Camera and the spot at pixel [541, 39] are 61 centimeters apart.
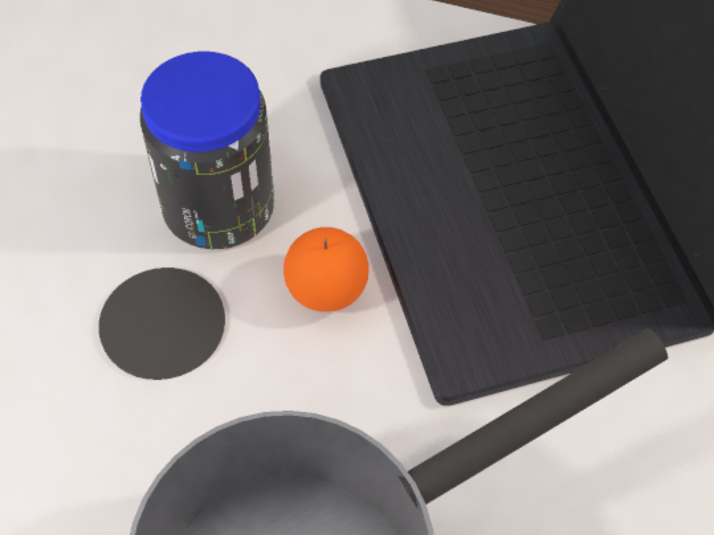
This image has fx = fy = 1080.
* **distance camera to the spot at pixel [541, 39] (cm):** 61
